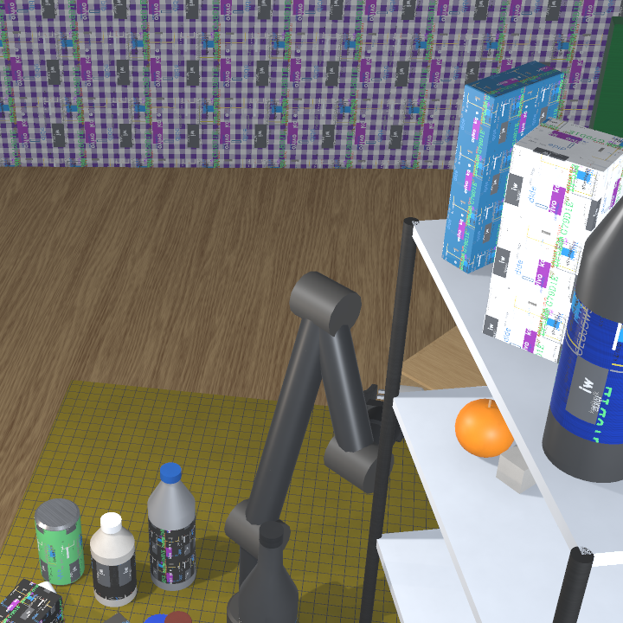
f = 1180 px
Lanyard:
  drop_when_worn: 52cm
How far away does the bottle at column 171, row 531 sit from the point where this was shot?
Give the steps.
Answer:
Physical size ≈ 6.7 cm
Opposite edges: (148, 526), (195, 526)
Apparent size = 195 - 148 = 47 px
Distance = focal length × physical size / apparent size = 1180 × 6.7 / 47 = 168.2 cm
